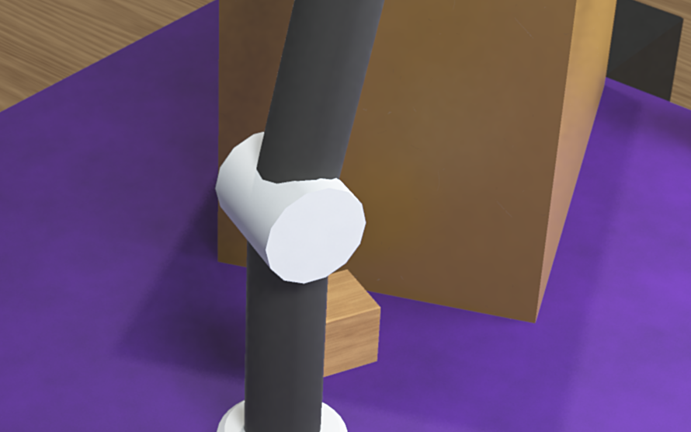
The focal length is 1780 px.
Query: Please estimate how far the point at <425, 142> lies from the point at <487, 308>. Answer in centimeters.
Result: 11.7 centimeters
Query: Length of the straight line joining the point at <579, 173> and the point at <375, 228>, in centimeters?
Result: 20.7 centimeters
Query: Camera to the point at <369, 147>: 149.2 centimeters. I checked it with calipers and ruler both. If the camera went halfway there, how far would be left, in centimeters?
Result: 74.6 centimeters
